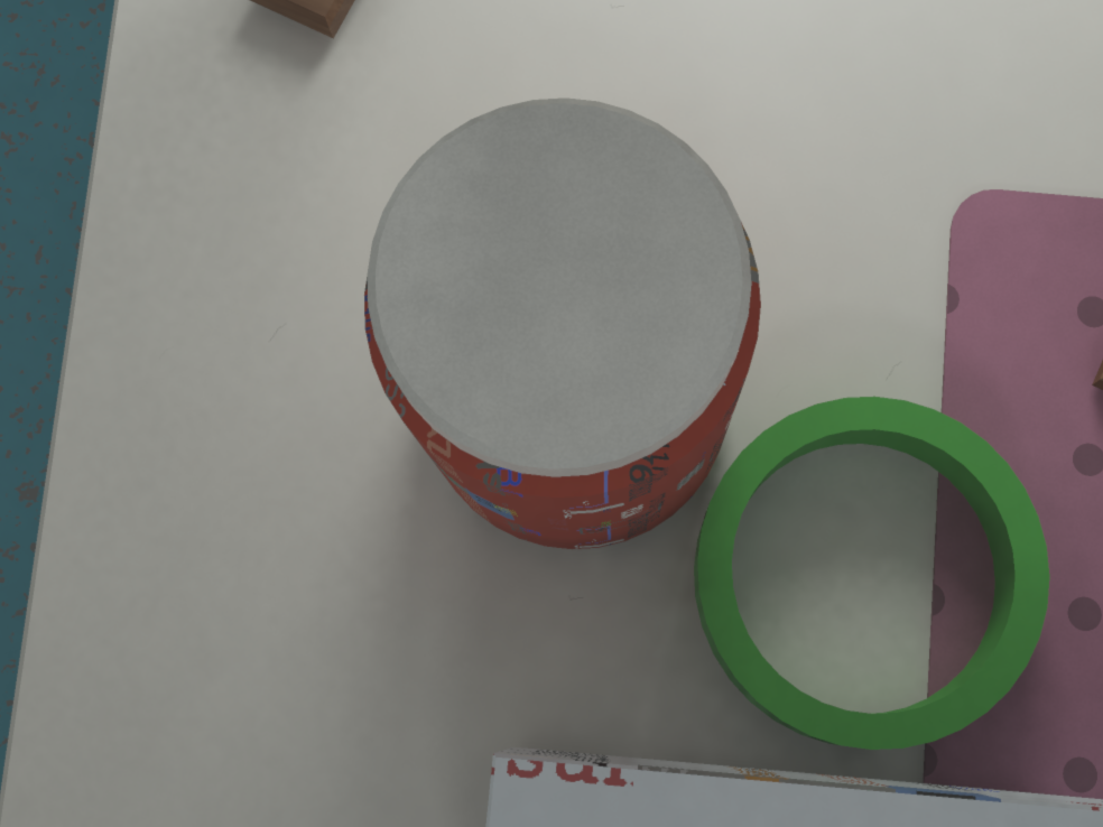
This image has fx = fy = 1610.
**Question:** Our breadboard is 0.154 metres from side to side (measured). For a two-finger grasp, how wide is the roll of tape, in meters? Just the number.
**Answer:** 0.094

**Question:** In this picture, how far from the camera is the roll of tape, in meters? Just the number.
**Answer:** 0.44

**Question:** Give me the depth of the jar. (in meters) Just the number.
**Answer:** 0.334

